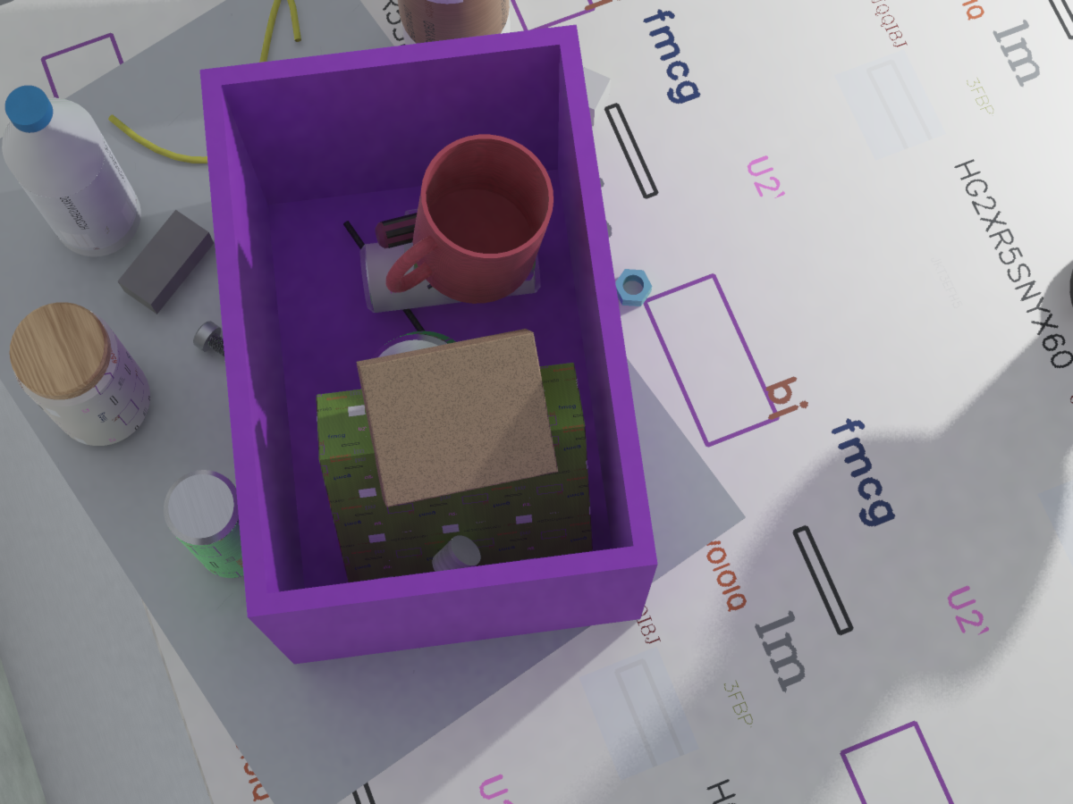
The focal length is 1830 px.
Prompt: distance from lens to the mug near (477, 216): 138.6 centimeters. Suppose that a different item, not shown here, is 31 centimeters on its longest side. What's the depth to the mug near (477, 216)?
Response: 138.6 centimeters

